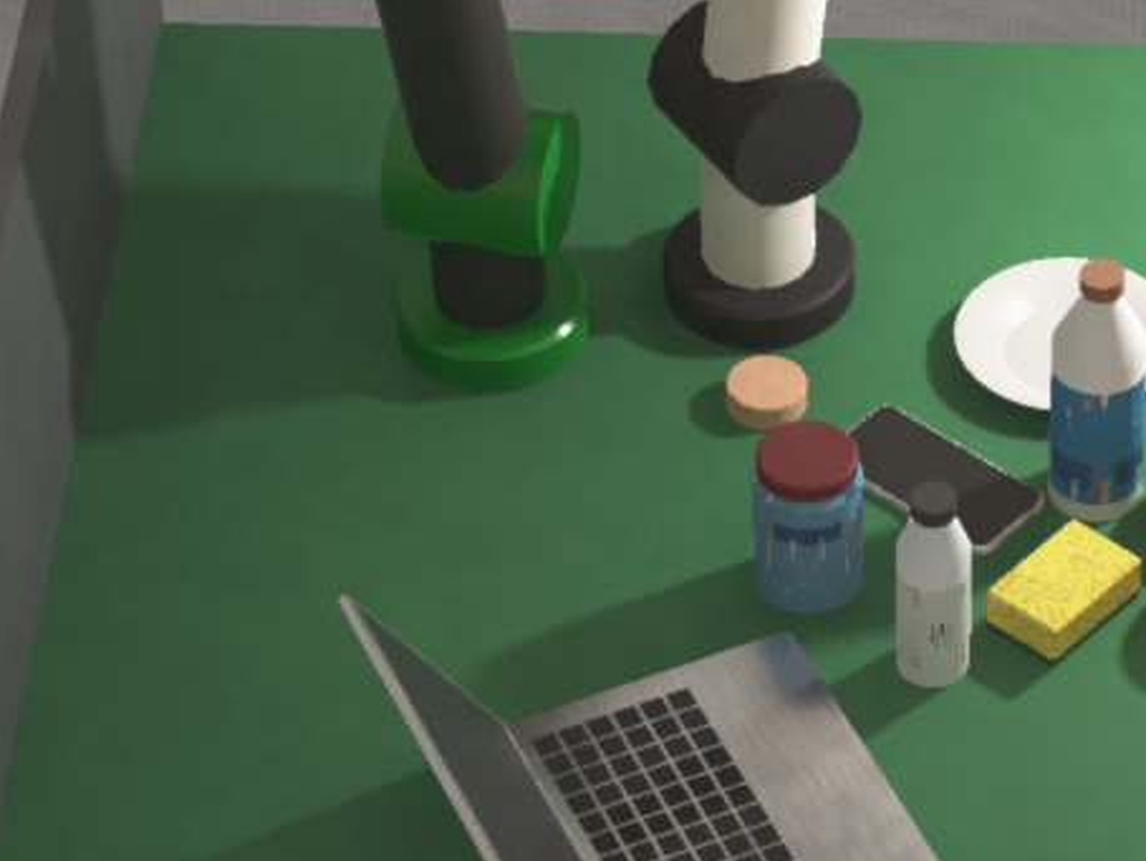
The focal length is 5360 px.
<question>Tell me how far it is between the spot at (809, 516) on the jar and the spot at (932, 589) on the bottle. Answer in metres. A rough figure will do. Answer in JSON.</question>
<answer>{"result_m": 0.1}</answer>
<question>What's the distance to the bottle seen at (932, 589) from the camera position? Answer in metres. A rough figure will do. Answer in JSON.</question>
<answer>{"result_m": 3.5}</answer>
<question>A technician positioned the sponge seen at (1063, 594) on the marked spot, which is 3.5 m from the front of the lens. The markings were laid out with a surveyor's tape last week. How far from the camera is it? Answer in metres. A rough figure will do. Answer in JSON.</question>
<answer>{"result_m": 3.5}</answer>
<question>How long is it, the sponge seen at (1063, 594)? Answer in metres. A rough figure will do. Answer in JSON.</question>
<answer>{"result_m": 0.1}</answer>
